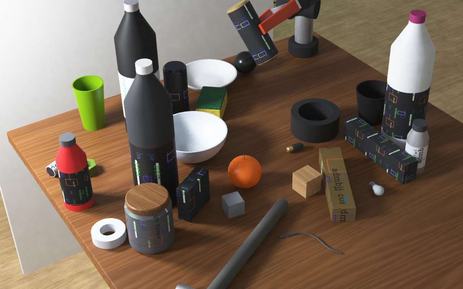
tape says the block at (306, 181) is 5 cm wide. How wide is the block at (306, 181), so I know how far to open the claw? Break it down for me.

Real size ~ 5.0 cm (your figure)
So the width is 5.0 cm.
